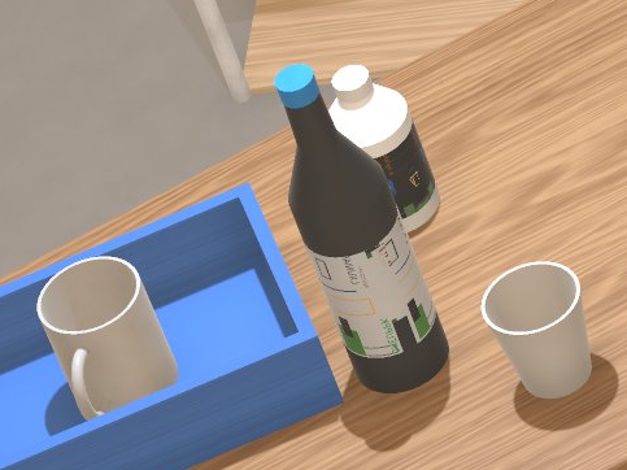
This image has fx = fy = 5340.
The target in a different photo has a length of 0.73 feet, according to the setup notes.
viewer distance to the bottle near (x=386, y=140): 13.8 feet
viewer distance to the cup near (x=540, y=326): 13.4 feet
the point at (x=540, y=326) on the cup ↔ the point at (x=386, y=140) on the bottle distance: 0.7 feet
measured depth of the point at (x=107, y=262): 13.7 feet
